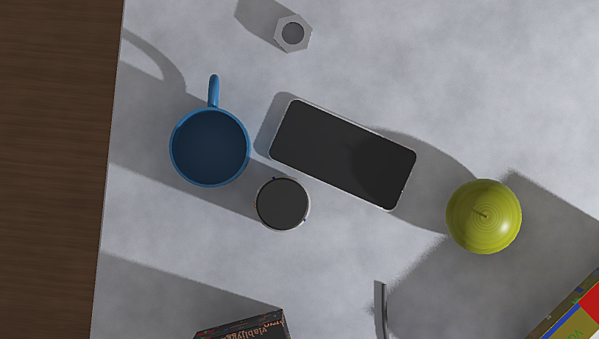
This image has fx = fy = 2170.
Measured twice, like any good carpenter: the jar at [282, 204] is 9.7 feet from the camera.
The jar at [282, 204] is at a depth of 9.7 feet.
